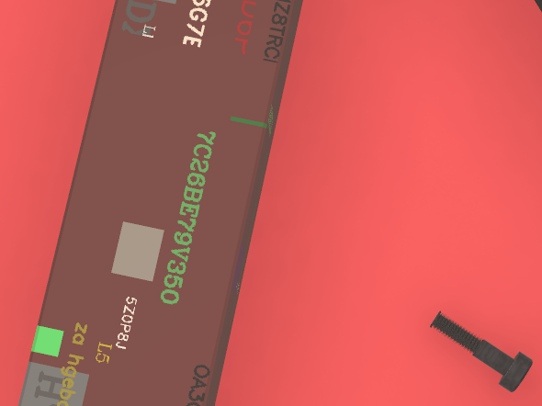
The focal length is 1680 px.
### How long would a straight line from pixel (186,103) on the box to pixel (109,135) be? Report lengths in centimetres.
1.9 cm

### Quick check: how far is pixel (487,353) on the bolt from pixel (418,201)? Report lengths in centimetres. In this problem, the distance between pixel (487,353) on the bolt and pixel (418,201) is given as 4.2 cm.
4.2 cm

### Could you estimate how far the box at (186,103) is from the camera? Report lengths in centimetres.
39.1 cm

